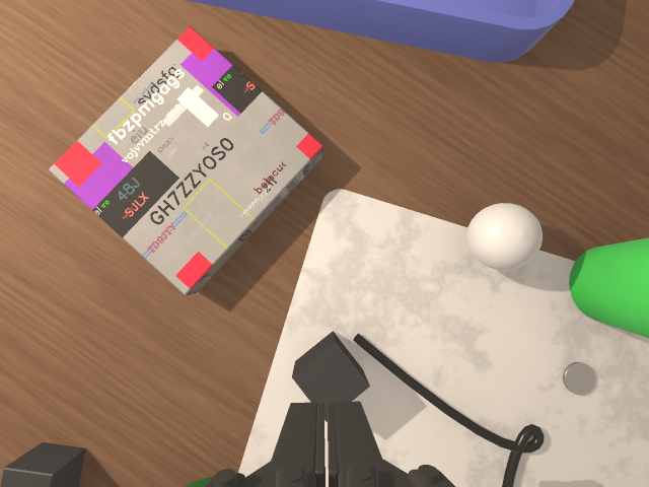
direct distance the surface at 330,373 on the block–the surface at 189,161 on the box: 145 mm
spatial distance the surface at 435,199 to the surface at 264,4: 167 mm
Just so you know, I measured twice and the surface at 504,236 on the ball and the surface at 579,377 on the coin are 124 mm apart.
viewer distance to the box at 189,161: 215 mm
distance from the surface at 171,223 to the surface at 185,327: 72 mm
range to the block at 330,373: 200 mm
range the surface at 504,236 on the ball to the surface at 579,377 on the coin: 124 mm
